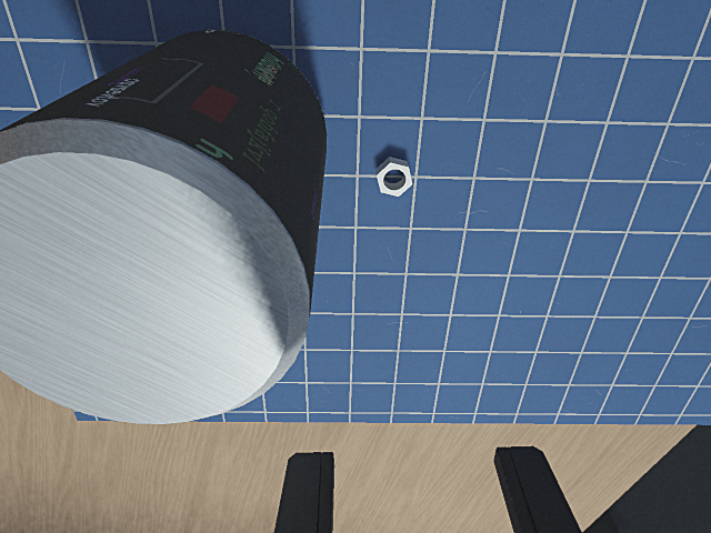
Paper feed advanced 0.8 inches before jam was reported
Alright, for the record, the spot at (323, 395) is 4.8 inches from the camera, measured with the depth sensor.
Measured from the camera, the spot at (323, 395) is 4.8 inches away.
